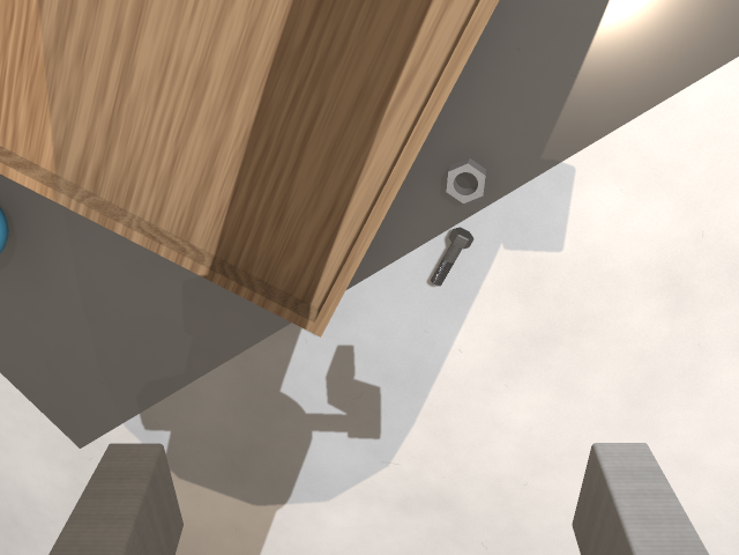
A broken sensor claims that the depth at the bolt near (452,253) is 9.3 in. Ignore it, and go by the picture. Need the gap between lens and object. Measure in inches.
roughly 11.9 in
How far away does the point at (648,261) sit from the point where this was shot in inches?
roughly 11.5 in
